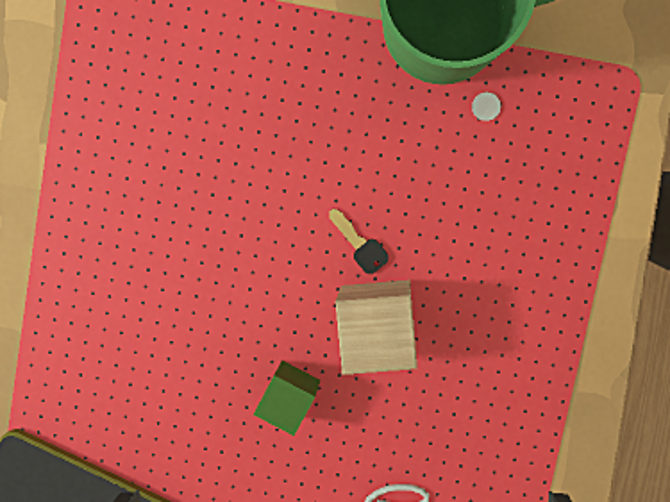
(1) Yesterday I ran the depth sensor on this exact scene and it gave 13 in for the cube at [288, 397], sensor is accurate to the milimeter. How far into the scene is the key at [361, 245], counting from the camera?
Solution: 13.2 in
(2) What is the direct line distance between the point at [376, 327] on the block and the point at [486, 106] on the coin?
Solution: 4.7 in
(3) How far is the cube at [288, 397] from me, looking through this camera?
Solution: 13 in
